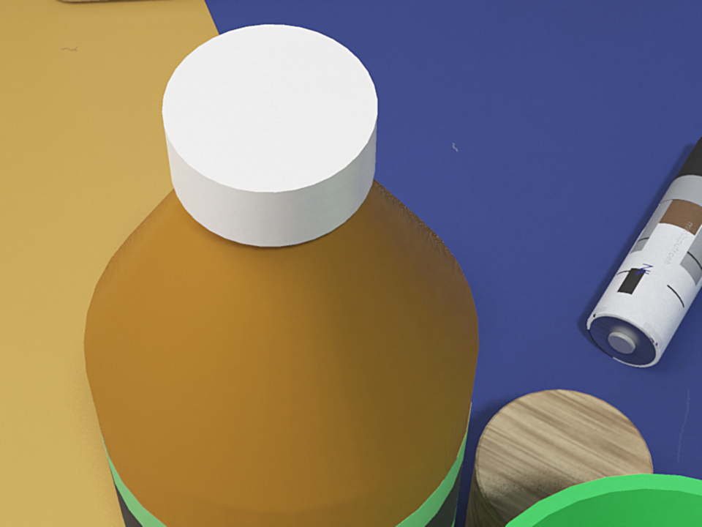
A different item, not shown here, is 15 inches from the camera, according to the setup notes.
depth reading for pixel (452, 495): 11.8 inches
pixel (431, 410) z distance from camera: 10.4 inches
